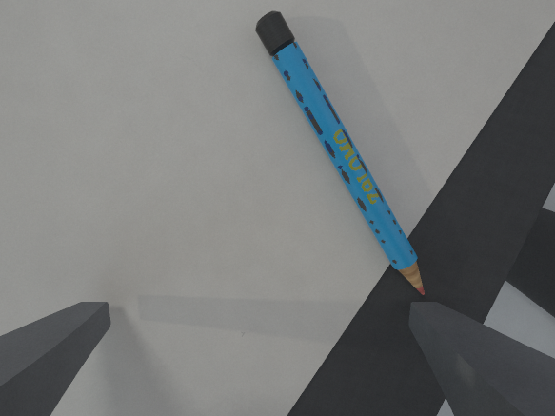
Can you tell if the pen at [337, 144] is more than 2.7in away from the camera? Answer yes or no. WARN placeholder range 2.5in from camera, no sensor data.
yes
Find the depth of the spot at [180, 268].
approx. 4.2in
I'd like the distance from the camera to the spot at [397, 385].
approx. 4.5in
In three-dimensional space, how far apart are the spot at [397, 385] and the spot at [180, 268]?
approx. 3.1in
